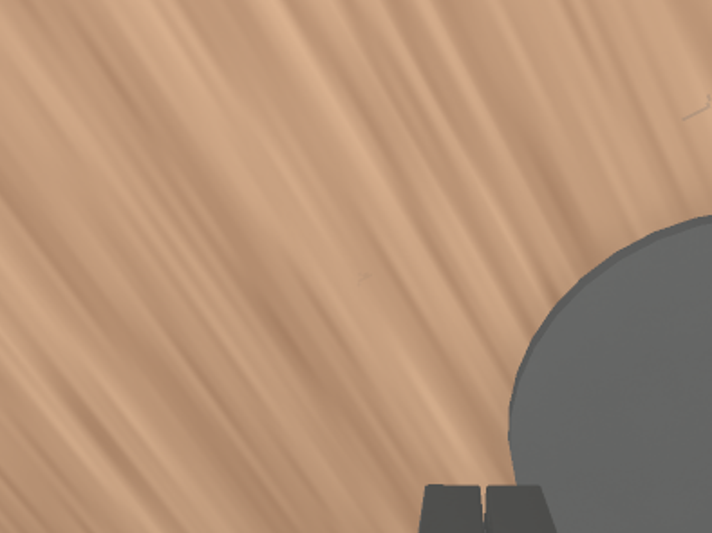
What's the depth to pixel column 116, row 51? 6.6 inches
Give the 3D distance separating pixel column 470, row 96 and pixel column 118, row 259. 2.8 inches
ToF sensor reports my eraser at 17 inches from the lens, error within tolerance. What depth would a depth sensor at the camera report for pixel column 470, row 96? 6.6 inches
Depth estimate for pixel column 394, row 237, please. 7 inches
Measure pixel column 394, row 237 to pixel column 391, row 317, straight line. 0.6 inches
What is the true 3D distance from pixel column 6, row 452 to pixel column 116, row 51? 3.4 inches
